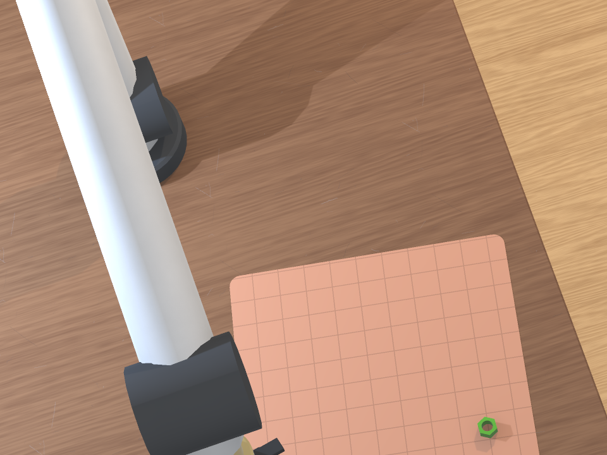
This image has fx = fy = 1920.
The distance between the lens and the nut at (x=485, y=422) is 2.08 m.
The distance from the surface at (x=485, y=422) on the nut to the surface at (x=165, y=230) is 0.47 m.
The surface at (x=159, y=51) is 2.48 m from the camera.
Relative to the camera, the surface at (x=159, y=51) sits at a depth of 2.48 m.
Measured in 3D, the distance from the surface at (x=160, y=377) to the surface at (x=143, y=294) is 0.09 m.
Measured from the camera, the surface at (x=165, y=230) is 1.89 m away.
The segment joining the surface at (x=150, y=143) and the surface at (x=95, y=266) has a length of 0.17 m.
